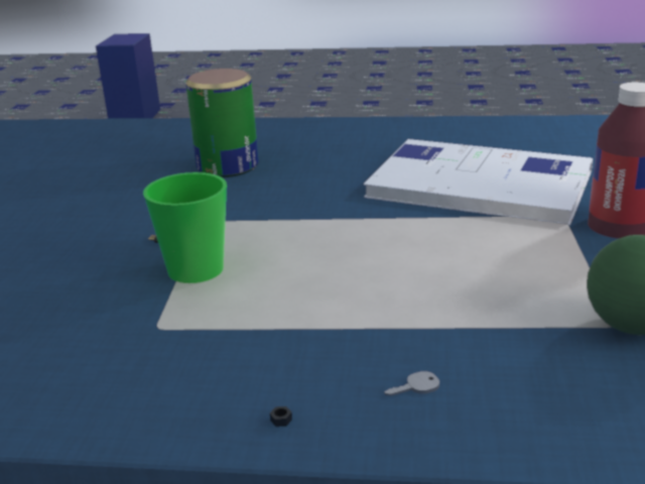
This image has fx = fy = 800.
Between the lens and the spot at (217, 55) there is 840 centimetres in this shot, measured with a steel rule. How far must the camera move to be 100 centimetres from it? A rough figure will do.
740 centimetres.
